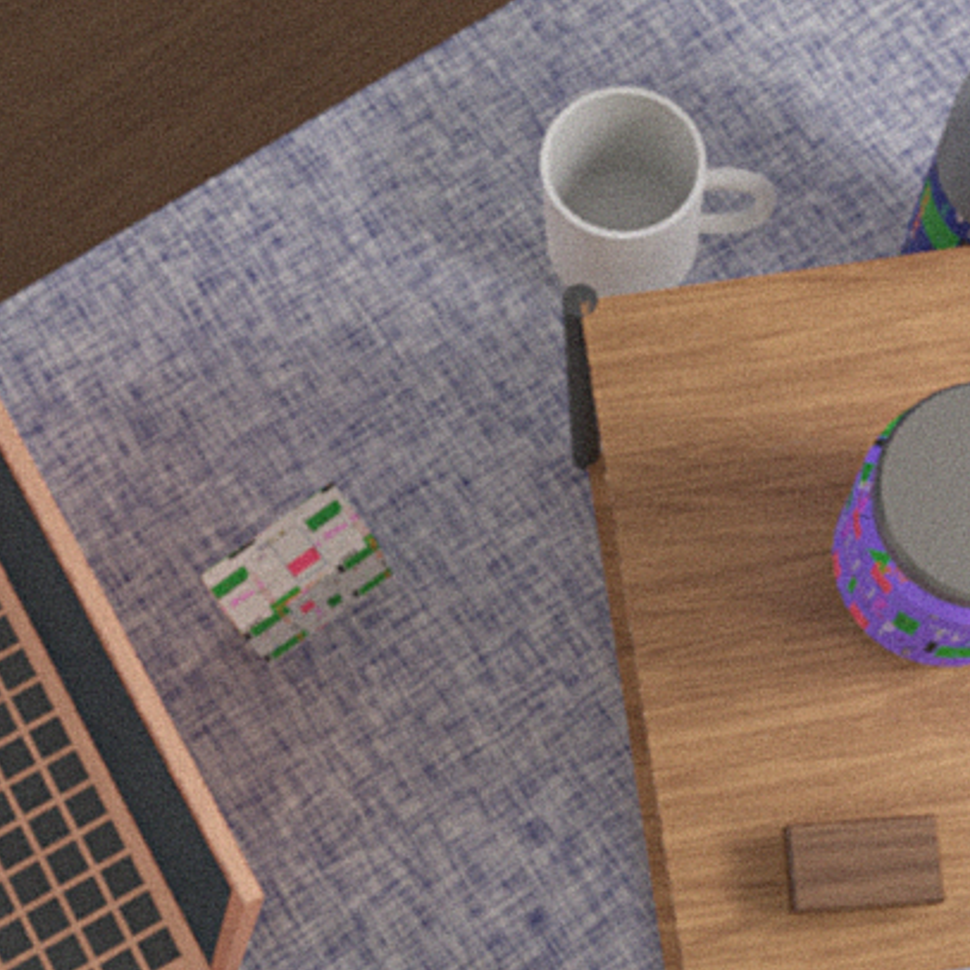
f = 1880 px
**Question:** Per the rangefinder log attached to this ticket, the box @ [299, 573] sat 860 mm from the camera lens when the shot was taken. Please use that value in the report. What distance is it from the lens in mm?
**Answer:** 860mm

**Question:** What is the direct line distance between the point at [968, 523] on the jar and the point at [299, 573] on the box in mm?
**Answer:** ~354mm

